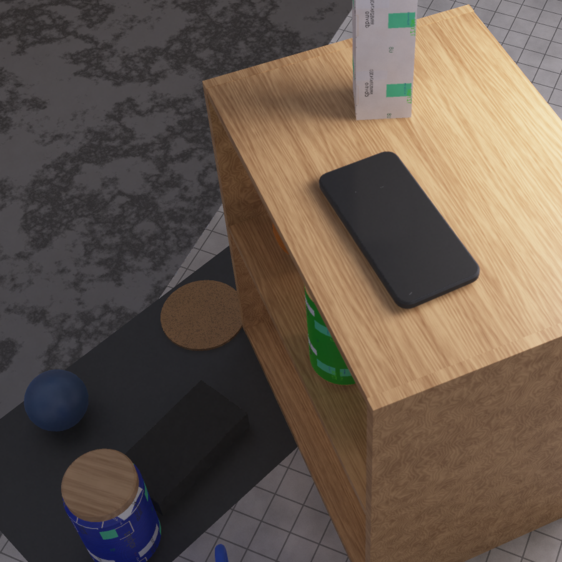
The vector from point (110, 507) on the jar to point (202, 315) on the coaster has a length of 33 cm.
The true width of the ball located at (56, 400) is 6 cm.
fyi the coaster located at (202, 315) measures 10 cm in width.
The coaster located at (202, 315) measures 10 cm across.
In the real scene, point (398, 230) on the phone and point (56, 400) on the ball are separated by 52 cm, point to point.
